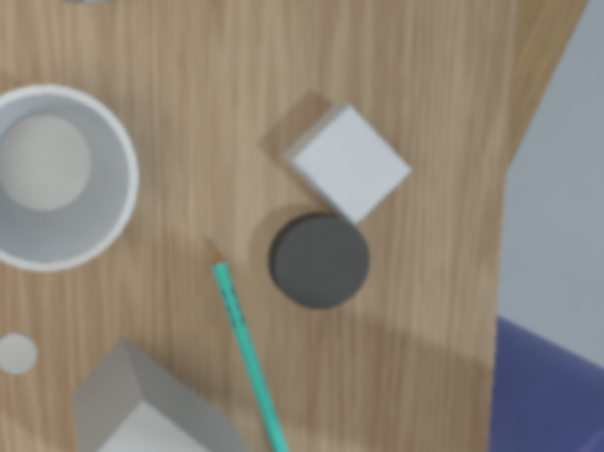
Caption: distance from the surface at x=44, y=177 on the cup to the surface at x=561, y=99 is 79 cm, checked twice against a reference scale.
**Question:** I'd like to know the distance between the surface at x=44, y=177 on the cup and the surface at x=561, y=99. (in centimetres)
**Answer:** 79 cm

